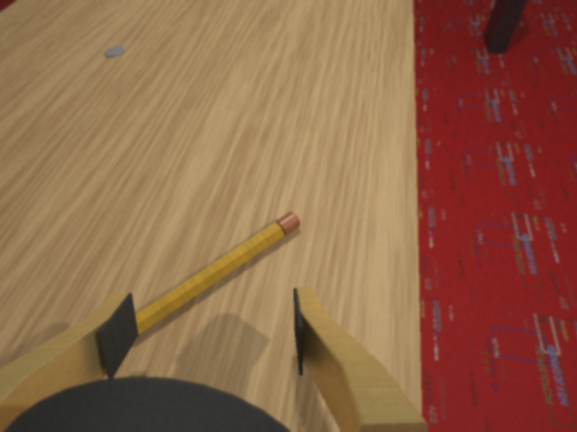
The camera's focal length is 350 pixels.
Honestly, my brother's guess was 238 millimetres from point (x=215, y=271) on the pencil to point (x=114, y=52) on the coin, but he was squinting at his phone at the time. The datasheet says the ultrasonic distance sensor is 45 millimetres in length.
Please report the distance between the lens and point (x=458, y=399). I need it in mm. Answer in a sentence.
Point (x=458, y=399) sits 823 millimetres from the camera.
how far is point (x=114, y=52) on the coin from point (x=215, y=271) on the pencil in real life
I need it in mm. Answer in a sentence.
Taking depth into account, point (x=215, y=271) on the pencil and point (x=114, y=52) on the coin are 284 millimetres apart.
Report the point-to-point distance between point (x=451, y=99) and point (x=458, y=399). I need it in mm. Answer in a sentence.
Going straight from point (x=451, y=99) to point (x=458, y=399) covers 1153 millimetres.
